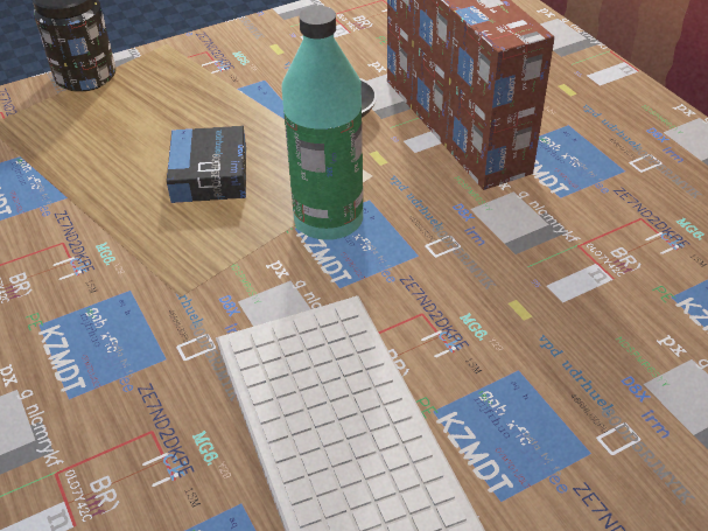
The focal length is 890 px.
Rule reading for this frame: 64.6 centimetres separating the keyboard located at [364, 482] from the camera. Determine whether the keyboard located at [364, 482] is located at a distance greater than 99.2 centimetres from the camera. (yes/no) No.
